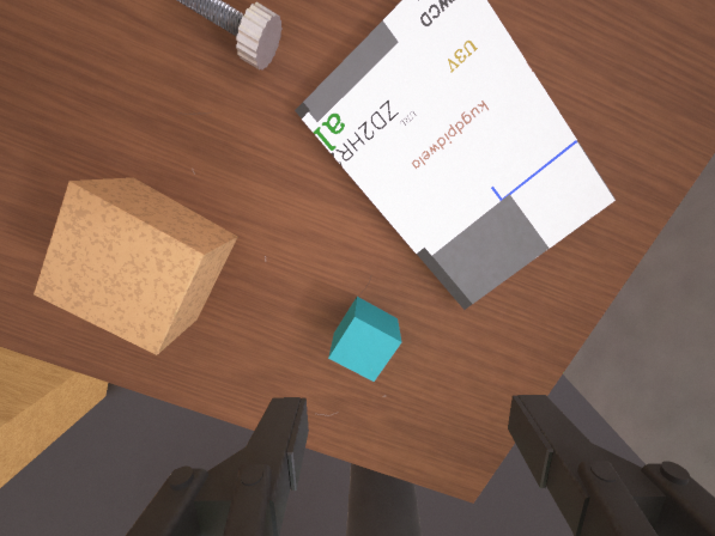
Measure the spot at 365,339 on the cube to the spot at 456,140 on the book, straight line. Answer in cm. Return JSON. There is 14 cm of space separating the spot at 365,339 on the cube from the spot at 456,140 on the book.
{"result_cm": 14}
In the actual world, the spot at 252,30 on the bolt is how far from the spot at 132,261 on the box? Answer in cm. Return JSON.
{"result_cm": 14.4}
